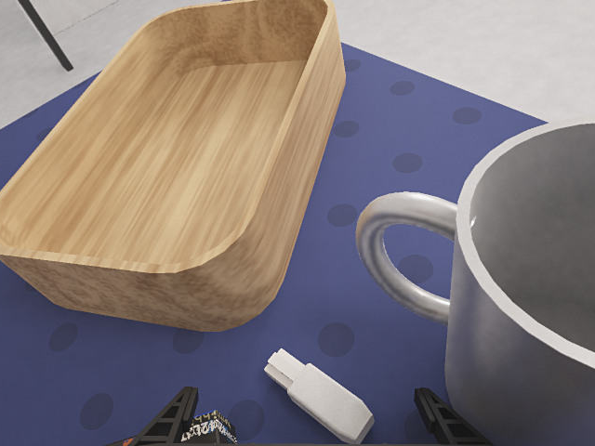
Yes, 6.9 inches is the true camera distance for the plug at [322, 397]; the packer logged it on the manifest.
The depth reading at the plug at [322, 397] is 6.9 inches.
